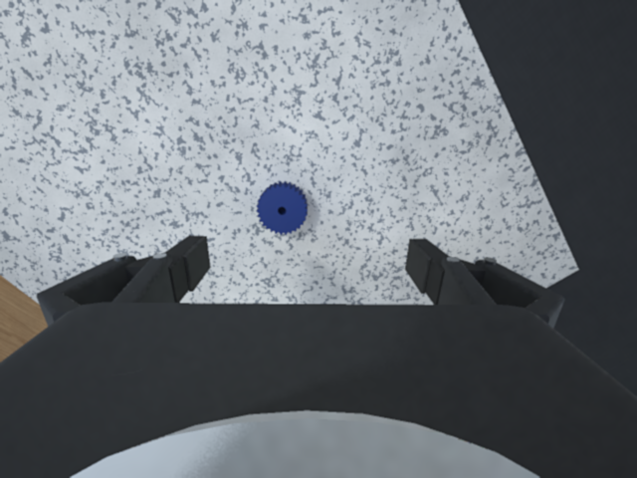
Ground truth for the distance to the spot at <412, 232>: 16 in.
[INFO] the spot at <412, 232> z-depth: 16 in
